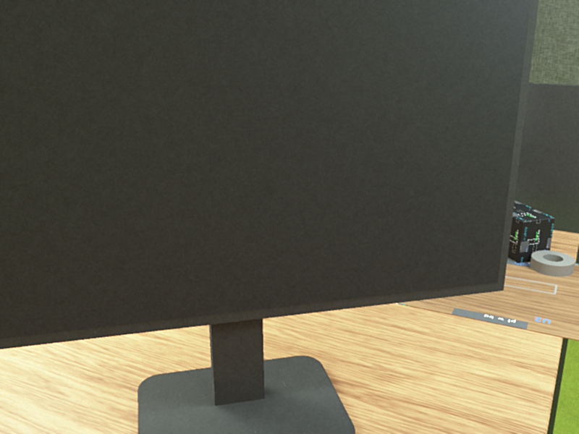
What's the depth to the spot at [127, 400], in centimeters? approximately 69.4 cm
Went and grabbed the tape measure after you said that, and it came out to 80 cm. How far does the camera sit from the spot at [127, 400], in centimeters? 80 cm
